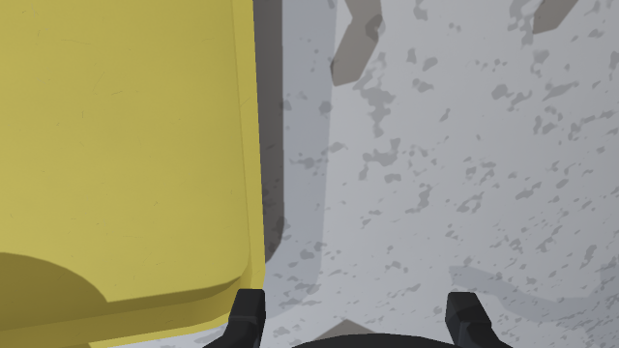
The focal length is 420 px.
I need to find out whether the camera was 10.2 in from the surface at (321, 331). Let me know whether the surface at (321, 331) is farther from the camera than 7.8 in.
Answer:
Yes.
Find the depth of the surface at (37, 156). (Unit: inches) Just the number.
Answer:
6.8
